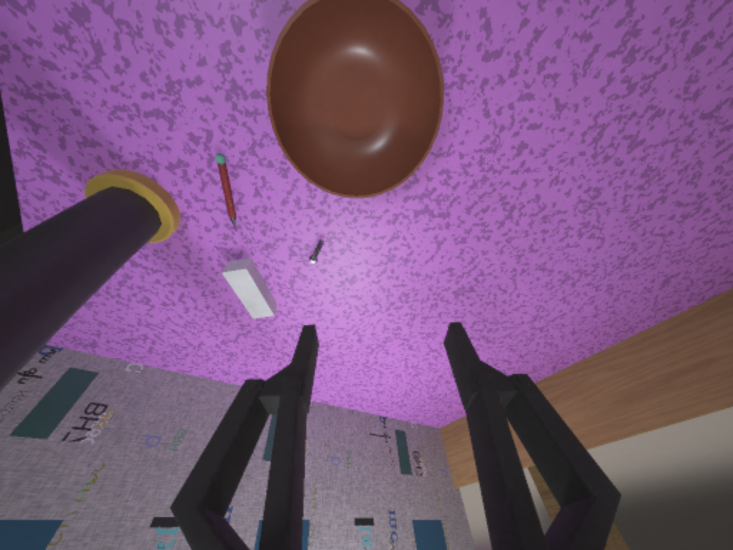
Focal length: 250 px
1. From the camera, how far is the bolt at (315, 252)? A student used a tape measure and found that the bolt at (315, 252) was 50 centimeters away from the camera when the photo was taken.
50 centimeters
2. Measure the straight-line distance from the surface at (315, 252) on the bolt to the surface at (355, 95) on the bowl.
26.9 centimeters
